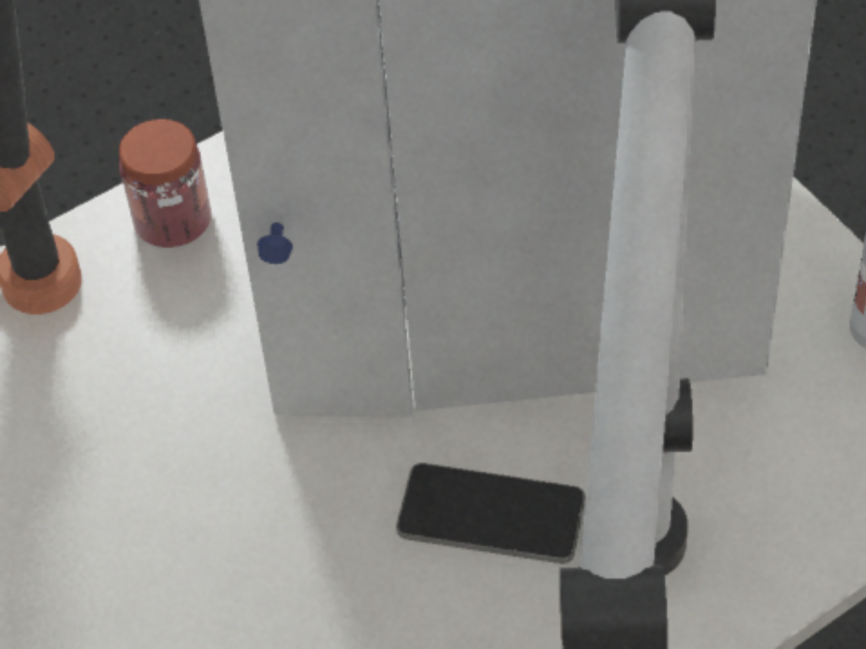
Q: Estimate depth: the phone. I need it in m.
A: About 1.86 meters from the camera.
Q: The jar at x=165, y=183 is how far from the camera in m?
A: The camera is 1.96 meters from the jar at x=165, y=183.
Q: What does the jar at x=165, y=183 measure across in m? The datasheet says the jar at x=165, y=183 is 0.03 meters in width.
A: 0.03 meters, going by the figure you gave.
